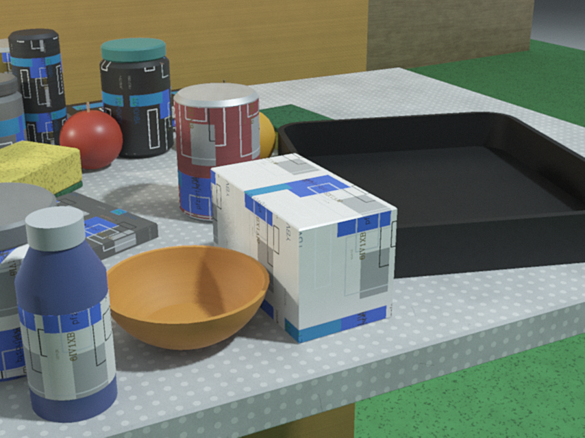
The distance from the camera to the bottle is 42 cm.
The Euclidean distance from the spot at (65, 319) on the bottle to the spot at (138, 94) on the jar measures 46 cm.
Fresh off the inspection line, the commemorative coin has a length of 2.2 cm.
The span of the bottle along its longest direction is 12 cm.
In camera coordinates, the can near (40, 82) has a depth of 85 cm.
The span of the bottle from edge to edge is 5 cm.
